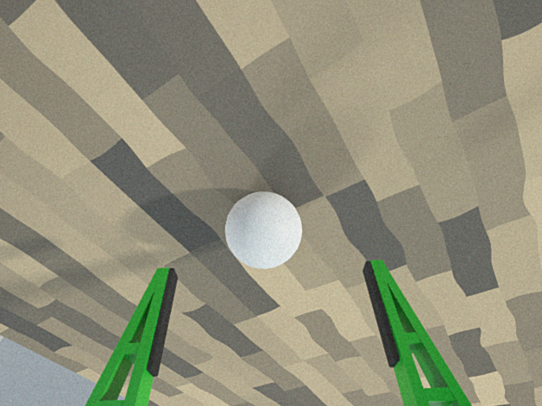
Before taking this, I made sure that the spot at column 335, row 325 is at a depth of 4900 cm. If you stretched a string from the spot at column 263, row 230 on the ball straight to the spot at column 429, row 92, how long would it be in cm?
Straight line: 7.4 cm.
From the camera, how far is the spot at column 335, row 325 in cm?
That 4900 cm doesn't fit this picture. I'd estimate 19.2 cm.
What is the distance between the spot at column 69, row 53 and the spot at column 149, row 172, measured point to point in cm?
4.8 cm
